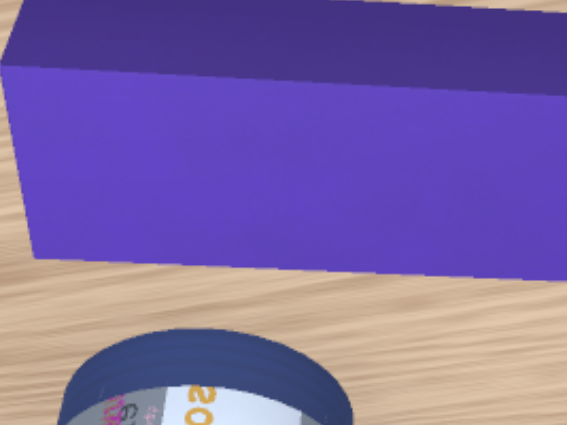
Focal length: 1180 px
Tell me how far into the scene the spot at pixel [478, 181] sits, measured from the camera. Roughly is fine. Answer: 0.19 m.
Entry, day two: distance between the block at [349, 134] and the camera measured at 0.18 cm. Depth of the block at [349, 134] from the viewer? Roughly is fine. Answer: It looks closer to 0.18 m, so I'd double-check that 0.18 cm.
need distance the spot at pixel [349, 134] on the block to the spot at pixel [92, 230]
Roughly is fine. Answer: 0.05 m.
